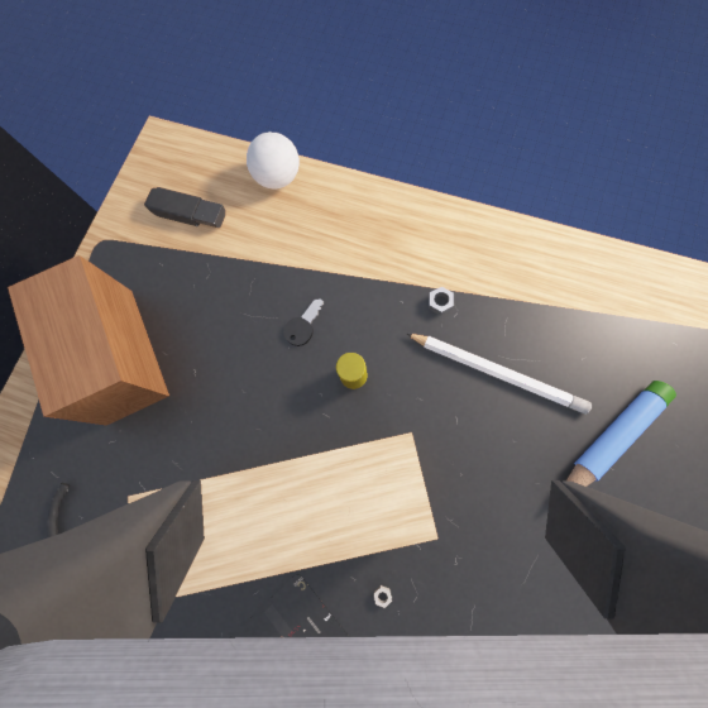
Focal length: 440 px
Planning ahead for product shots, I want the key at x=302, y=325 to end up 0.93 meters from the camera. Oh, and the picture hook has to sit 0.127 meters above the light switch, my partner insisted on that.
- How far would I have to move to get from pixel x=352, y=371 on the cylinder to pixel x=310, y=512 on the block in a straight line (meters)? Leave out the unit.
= 0.094
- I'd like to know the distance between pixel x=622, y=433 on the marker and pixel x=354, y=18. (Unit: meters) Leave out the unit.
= 1.671
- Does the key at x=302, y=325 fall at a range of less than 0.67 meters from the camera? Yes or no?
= yes
